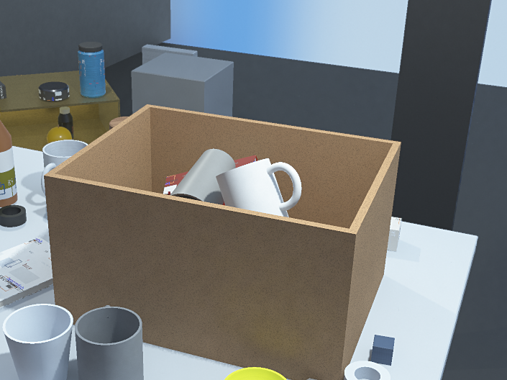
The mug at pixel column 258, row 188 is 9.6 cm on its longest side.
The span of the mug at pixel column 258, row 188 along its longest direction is 9.6 cm.
